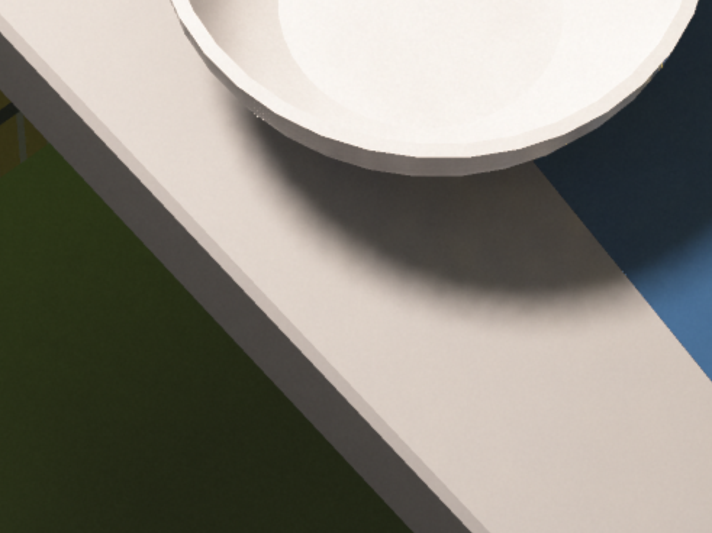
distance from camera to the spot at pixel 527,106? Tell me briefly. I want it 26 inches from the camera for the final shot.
I'd say 26.2 inches.

